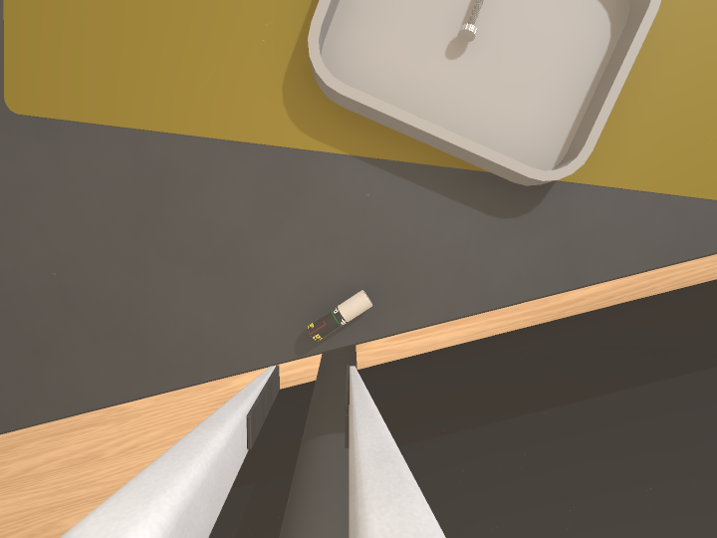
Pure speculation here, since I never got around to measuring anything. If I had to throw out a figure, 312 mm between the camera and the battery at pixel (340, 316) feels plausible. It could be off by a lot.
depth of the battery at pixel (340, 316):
230 mm
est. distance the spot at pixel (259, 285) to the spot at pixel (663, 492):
536 mm
